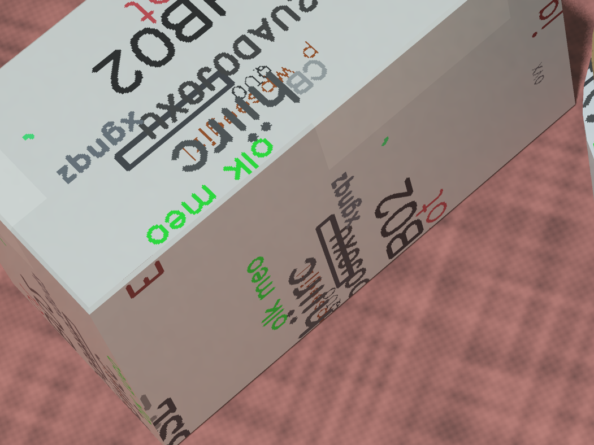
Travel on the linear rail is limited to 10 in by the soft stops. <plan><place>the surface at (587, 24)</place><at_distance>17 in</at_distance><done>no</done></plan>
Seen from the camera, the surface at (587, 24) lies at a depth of 21 in.
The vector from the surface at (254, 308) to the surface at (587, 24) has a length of 5 in.
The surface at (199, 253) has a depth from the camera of 18 in.
